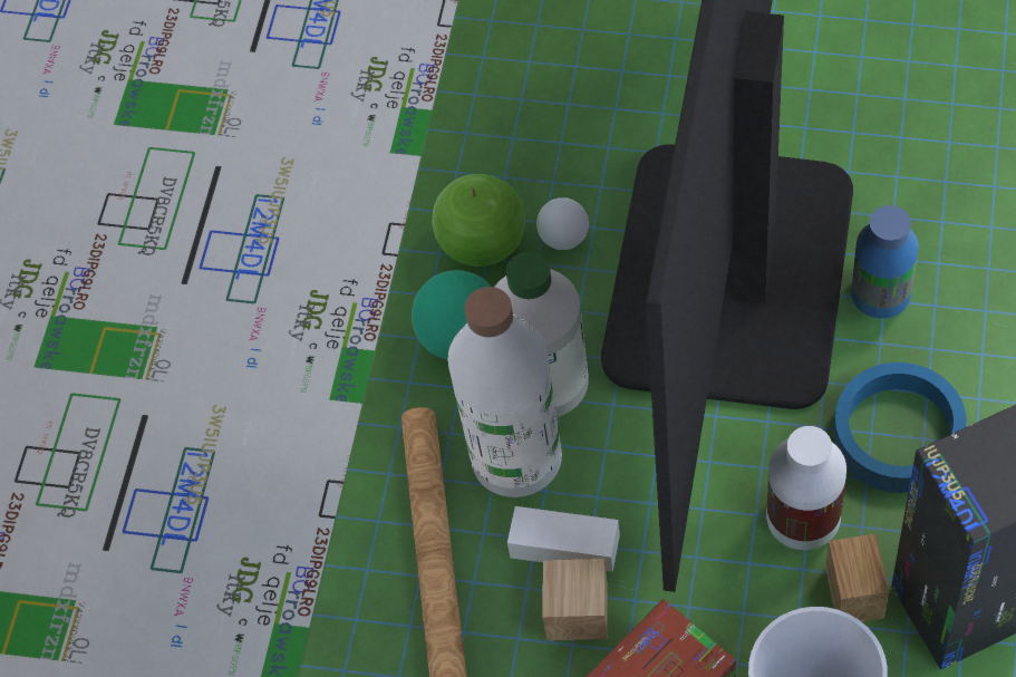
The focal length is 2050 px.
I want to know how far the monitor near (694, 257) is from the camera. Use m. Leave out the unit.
1.192
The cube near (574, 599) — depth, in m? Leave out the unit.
1.389
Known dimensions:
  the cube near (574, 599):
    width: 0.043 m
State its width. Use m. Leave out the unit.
0.043
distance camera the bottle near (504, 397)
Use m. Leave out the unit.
1.339
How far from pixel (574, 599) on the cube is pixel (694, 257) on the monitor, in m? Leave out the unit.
0.305
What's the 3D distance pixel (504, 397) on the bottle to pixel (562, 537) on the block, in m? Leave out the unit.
0.133
